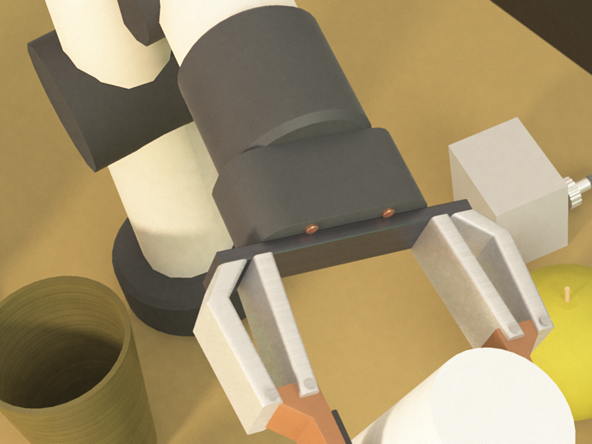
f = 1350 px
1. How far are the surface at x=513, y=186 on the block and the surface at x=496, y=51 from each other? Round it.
Somewhere around 7 inches.
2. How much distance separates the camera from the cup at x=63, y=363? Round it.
It's 29 inches away.
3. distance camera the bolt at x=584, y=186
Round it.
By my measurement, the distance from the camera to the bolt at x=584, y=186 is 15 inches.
The camera is 15 inches from the bolt at x=584, y=186.
